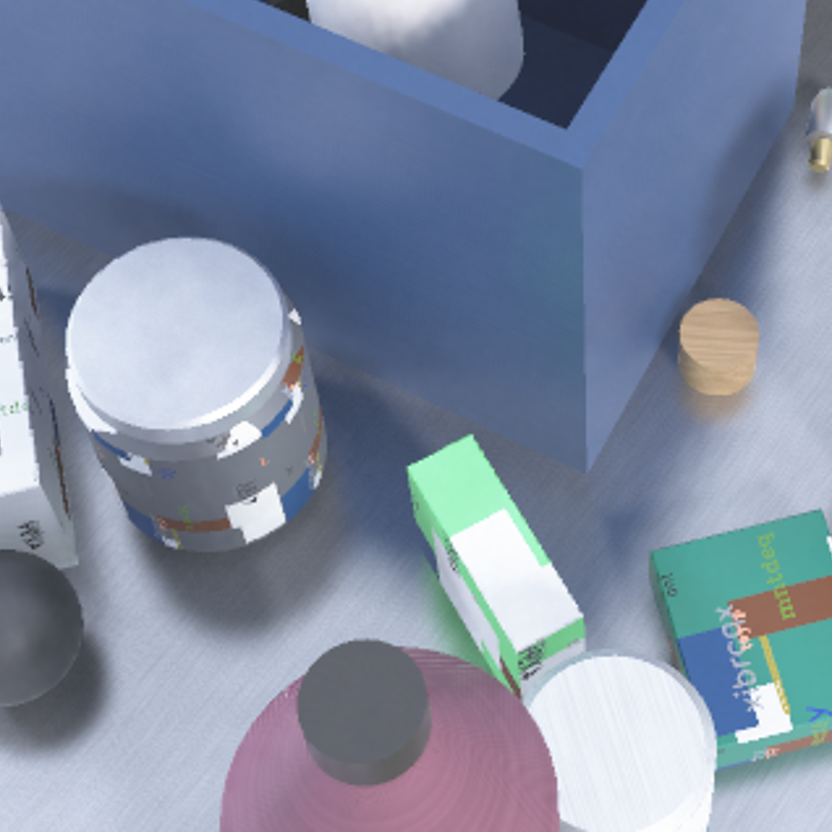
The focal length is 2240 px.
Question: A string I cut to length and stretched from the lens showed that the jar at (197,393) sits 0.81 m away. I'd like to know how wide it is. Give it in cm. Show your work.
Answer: Depth ≈ 81.0 cm (given)
Endpoints: (89, 440), (304, 348)
Size in pixels = sqrt((304 - 89)^2 + (440 - 348)^2) = 234 px
Real size = depth * size in pixels / focal length = 81.0 * 234 / 2240 = 8.5 cm
